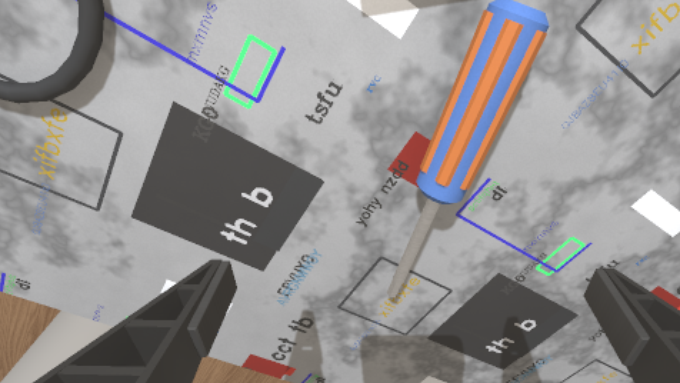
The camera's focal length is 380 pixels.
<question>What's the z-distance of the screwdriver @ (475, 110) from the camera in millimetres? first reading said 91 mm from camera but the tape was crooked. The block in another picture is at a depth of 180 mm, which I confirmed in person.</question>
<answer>128 mm.</answer>
